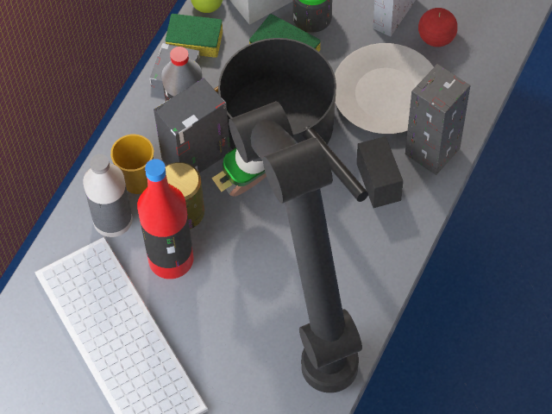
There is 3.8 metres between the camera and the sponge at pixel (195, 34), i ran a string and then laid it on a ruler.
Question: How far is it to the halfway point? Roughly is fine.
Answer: That would be 1.9 metres.

